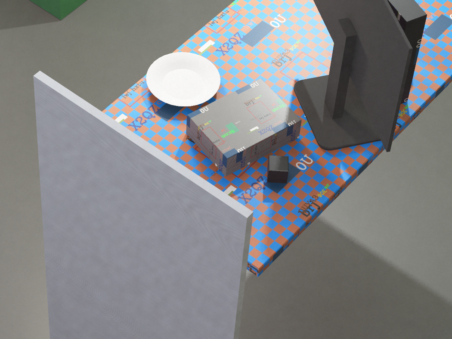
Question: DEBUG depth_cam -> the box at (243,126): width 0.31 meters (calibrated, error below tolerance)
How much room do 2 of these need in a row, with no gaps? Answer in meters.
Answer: 0.62 meters

